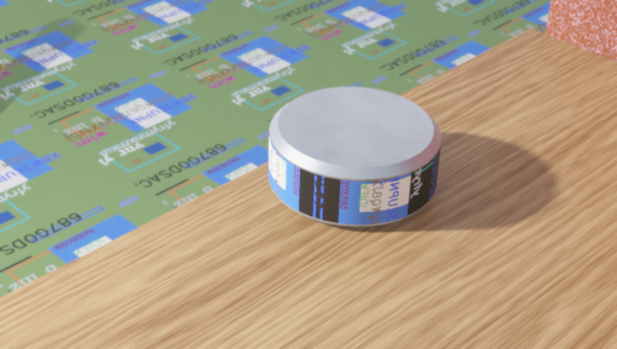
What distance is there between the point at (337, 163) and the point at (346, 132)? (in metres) 0.028 m
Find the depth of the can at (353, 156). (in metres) 0.511 m
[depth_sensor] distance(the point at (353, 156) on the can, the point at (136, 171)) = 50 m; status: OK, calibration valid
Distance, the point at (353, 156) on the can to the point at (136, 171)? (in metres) It looks closer to 1.376 m, so I'd double-check that 50 m.
